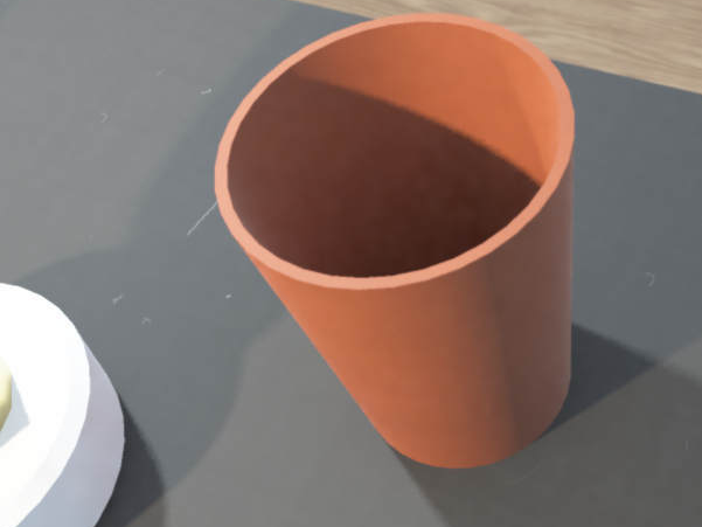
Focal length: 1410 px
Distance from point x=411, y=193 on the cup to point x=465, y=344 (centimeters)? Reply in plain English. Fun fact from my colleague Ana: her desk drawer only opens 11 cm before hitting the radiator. ~7.5 cm
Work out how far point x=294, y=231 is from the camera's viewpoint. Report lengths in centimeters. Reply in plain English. That's 37 cm.
